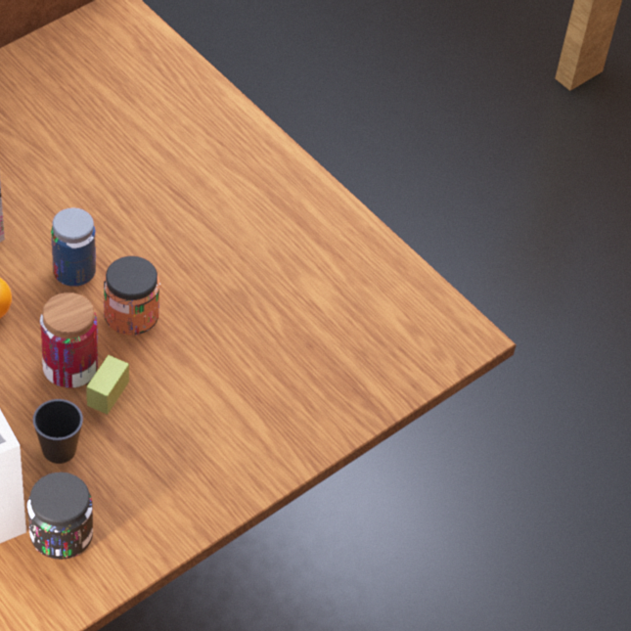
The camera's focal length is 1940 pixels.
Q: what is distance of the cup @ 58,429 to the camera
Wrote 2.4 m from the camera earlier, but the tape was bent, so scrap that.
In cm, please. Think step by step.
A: Actual size ≈ 9.3 cm
Edges: (58, 399), (58, 463)
Size in pixels = 463 - 399 = 64 px
Distance from the camera = focal length * actual size / size in pixels = 1940 * 9.3 / 64 = 281.9 cm
